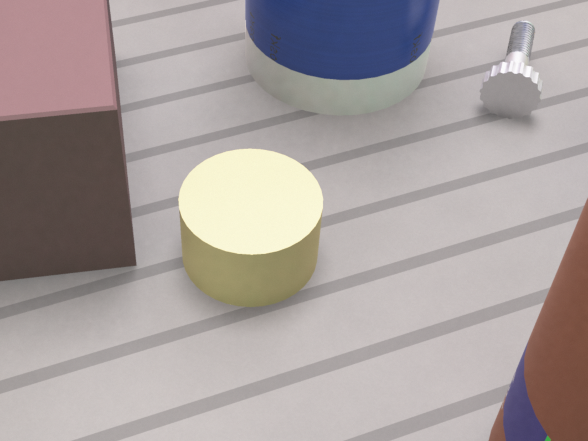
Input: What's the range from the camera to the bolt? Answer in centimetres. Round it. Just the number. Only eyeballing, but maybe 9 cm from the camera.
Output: 29
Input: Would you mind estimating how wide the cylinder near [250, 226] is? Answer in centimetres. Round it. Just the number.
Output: 4
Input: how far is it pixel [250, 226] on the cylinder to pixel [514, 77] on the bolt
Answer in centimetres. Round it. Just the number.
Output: 11
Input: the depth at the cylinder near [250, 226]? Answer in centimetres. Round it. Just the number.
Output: 24
